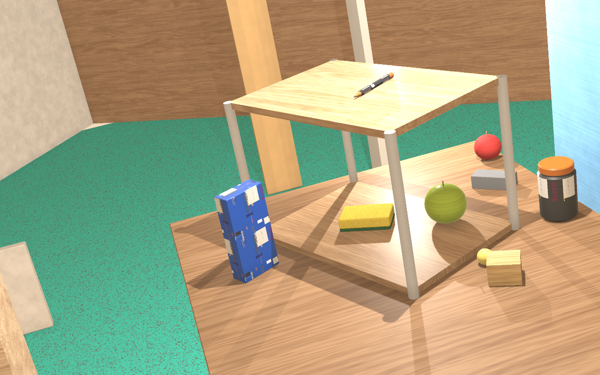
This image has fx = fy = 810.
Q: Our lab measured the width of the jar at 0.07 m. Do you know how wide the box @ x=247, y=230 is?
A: 0.1 m
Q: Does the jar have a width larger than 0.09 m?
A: no
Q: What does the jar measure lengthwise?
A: 0.13 m
